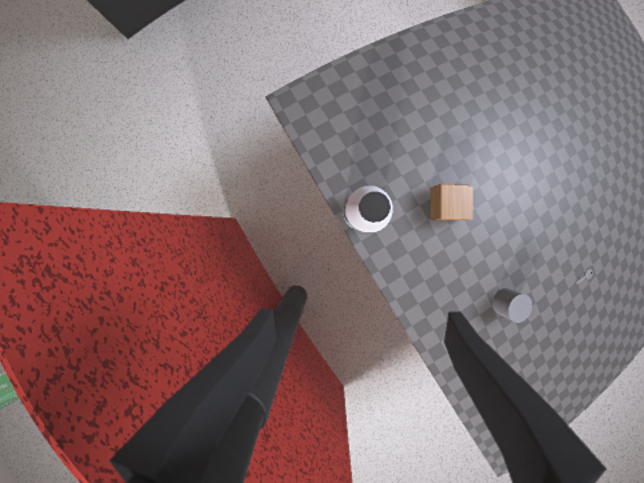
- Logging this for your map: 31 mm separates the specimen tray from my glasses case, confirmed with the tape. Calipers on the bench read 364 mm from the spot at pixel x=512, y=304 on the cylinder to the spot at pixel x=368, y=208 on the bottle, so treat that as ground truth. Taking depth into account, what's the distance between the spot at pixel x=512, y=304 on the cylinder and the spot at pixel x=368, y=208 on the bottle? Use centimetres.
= 36.4
